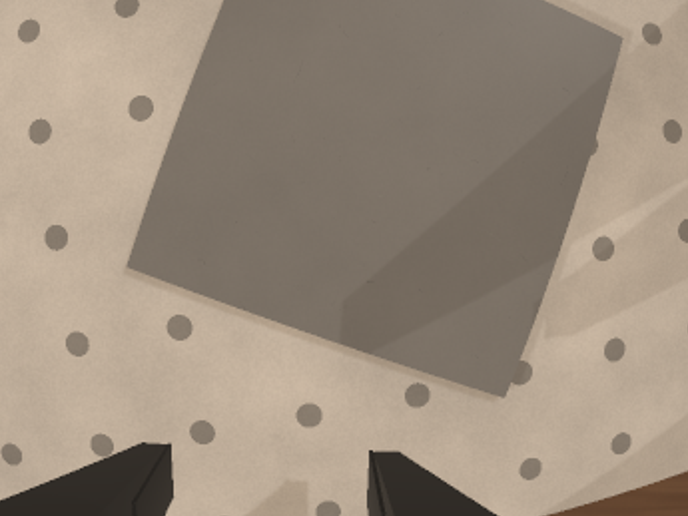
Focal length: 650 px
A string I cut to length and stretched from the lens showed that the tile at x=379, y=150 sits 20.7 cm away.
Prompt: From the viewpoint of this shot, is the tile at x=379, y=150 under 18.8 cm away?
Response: no

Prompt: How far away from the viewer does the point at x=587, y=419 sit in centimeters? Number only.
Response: 22.3

